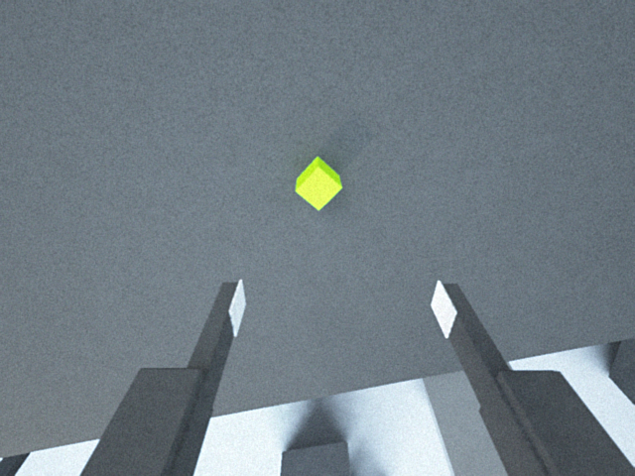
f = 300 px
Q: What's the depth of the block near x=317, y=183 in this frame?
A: 0.168 meters
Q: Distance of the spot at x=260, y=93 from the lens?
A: 0.16 meters
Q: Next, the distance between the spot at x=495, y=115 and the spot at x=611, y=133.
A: 0.073 meters
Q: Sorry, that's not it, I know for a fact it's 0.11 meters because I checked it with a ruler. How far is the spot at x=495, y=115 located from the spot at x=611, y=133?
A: 0.11 meters
